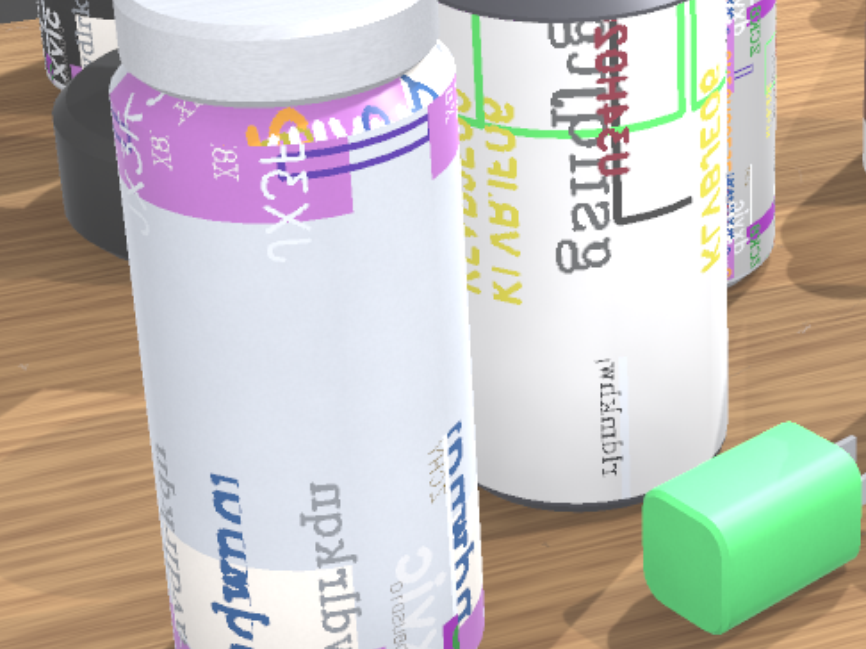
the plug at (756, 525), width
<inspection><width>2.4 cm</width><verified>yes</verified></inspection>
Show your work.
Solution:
Real size ≈ 2.4 cm (your figure)
No estimate is needed, so the answer is 2.4 cm.
